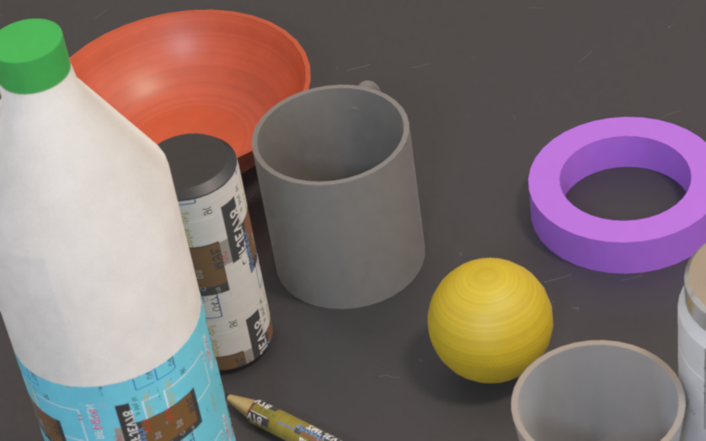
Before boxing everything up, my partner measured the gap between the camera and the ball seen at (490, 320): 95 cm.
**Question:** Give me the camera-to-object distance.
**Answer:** 95 cm

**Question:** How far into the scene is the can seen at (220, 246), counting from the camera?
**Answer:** 96.3 cm

